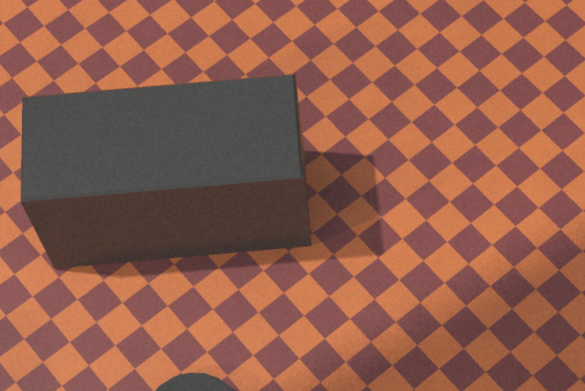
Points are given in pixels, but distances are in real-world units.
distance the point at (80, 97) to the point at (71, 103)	0.3 cm
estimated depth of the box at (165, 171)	37.5 cm
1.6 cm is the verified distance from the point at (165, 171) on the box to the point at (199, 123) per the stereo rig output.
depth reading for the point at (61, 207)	38.2 cm
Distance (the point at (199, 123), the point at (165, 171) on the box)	1.6 cm
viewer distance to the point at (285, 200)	38.6 cm
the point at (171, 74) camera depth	44.2 cm
